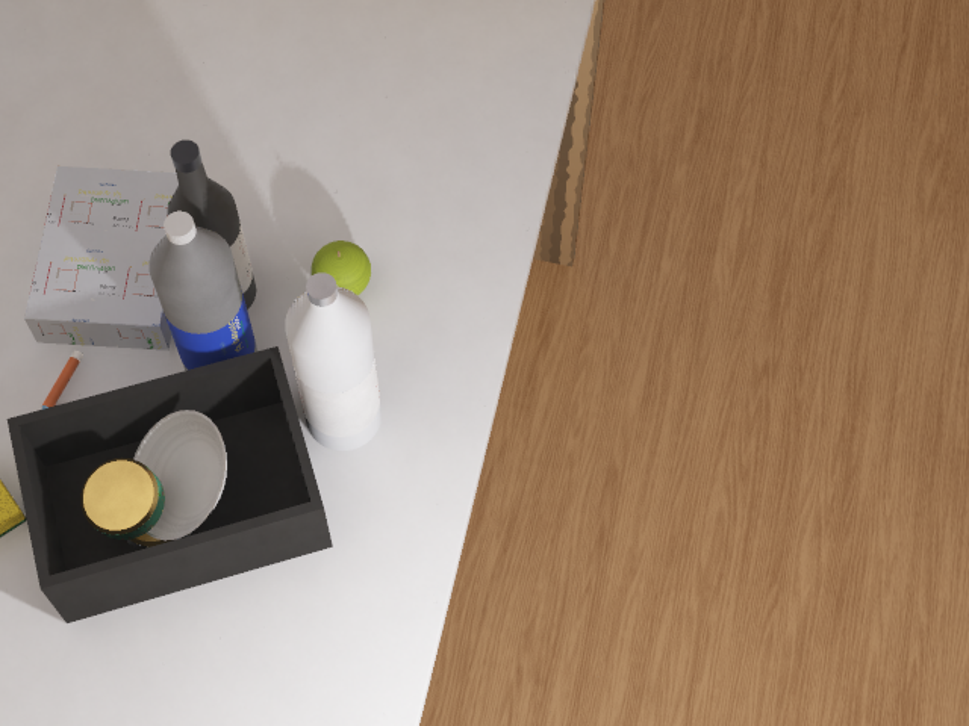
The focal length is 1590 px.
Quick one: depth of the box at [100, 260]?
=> 1.87 m
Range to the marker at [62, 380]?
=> 1.85 m
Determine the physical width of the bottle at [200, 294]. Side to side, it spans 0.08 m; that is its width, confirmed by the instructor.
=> 0.08 m
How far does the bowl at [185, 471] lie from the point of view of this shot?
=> 1.69 m
